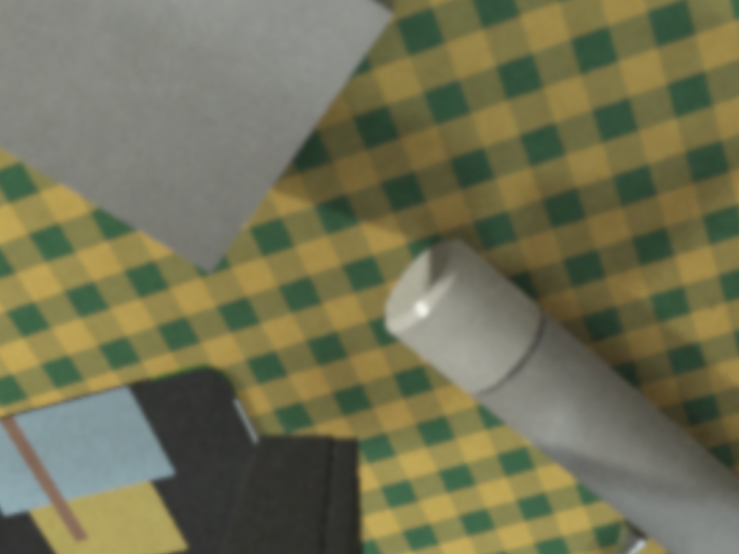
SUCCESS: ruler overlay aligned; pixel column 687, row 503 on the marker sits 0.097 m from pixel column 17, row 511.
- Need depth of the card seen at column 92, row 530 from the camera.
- 0.17 m
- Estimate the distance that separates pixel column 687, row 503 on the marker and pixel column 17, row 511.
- 0.097 m
